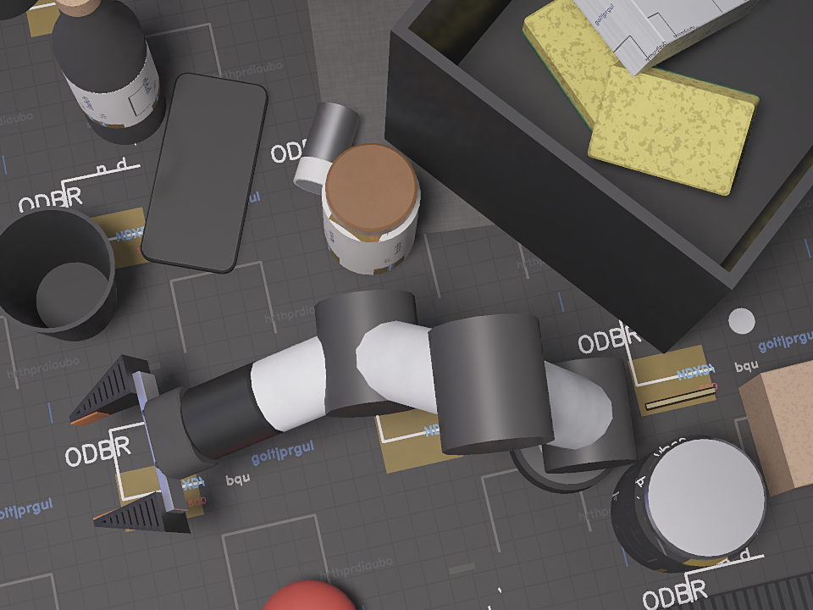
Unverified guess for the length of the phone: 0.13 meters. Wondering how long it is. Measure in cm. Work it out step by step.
Depth ≈ 119.9 cm
Edges: (185, 267), (223, 78)
Span in pixels = sqrt((223 - 185)^2 + (267 - 78)^2) = 193 px
Focal length ≈ 1640 px
True span = depth * span in pixels / focal length = 119.9 * 193 / 1640 = 14.1 cm
